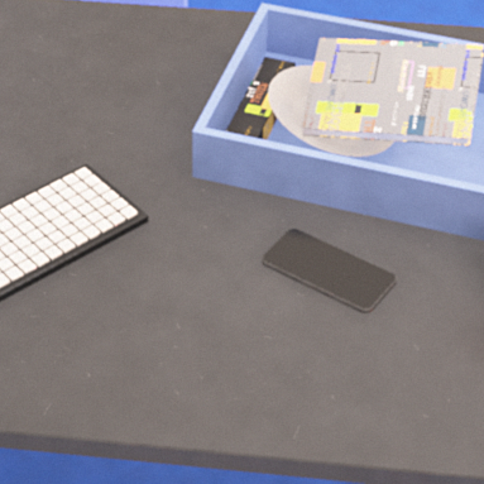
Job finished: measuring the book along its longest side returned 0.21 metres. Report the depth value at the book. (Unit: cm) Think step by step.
Real span ≈ 21.0 cm (as stated)
Endpoints: (310, 85), (476, 95)
Span in pixels = √((476 − 310)² + (95 − 85)²) = 166 px
Focal length ≈ 1550 px
Depth = focal length × real span / span in pixels = 1550 × 21.0 / 166 = 196.1 cm
